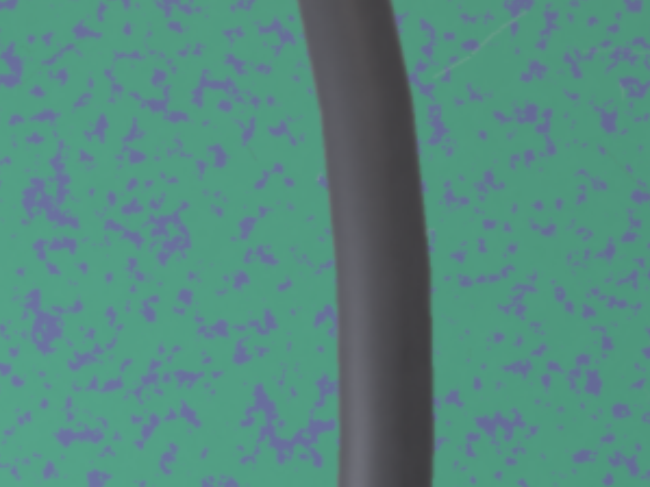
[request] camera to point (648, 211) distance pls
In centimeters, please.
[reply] I'd say 66.4cm.
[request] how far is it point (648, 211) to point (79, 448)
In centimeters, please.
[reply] Just about 11.9cm.
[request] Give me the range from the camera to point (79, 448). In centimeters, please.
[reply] Looks like 64.9cm.
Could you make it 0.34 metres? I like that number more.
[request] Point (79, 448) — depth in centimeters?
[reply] Point (79, 448) sits about 64.9cm away.
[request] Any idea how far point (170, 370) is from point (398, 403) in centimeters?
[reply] roughly 29.4cm
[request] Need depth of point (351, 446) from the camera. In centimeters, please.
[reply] Estimated at 36.3cm.
